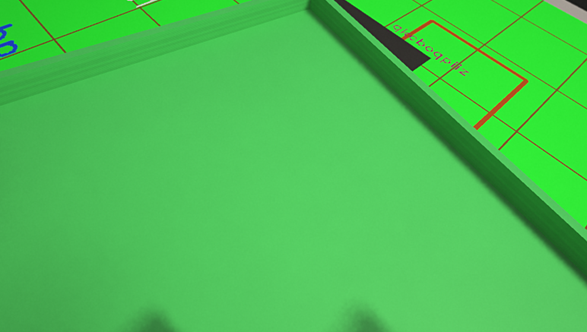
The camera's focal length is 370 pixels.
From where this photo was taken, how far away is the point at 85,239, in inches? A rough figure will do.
6 inches
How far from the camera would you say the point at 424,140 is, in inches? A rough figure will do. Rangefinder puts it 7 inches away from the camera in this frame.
7 inches
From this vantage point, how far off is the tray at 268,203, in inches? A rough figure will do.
6 inches
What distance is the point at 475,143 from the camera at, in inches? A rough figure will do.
6 inches
